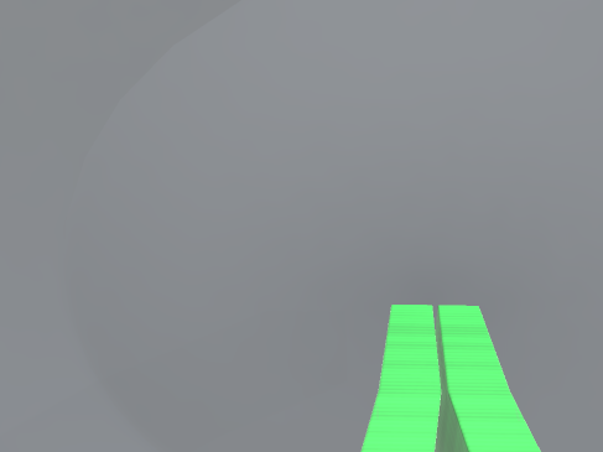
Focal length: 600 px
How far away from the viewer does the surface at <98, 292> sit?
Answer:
12.1cm.
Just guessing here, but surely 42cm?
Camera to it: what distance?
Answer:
12.1cm.
